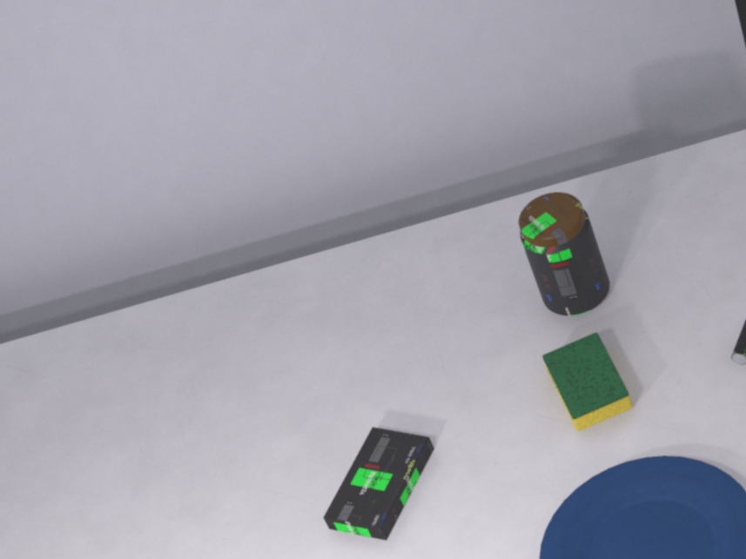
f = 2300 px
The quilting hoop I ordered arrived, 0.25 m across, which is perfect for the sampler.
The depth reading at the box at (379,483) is 2.38 m.
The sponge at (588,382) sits 2.4 m from the camera.
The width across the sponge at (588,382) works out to 0.07 m.
